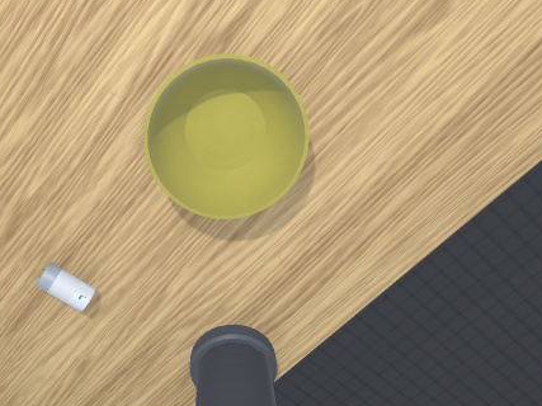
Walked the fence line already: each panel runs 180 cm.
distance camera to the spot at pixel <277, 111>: 40 cm
